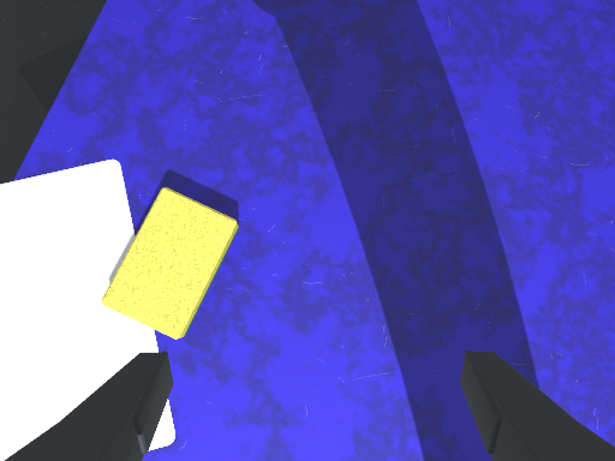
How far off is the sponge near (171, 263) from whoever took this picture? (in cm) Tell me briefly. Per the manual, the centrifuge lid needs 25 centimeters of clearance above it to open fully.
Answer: It's 38.8 centimeters away.
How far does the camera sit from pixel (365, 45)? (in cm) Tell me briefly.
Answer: 45.8 centimeters, roughly.
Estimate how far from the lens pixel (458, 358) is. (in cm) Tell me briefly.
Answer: The depth is 41.3 centimeters.
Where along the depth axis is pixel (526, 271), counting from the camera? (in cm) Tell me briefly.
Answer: 42.9 centimeters, roughly.
